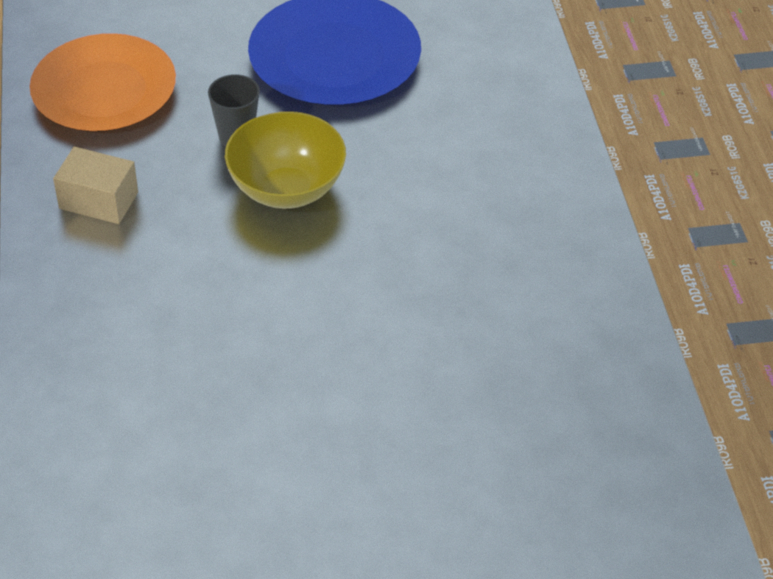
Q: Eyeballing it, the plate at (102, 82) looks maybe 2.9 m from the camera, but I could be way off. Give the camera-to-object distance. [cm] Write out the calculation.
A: Real size ≈ 21.3 cm
Endpoints: (30, 81), (174, 81)
Apparent size = 174 − 30 = 144 px
Focal length ≈ 1510 px
Depth = focal length × real size / apparent size = 1510 × 21.3 / 144 = 223.4 cm
